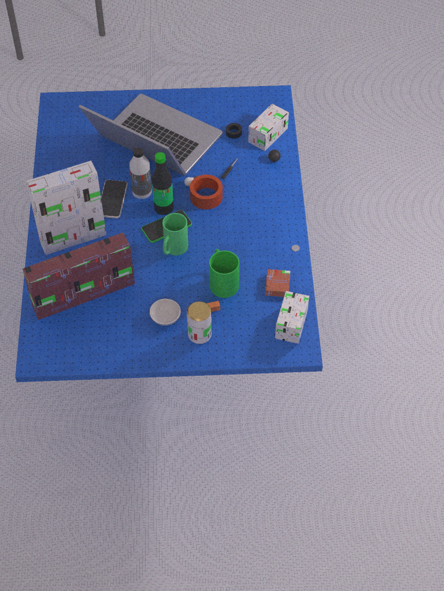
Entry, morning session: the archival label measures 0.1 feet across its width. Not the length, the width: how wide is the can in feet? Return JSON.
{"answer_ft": 0.2}
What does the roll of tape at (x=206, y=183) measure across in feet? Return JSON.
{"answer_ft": 0.3}
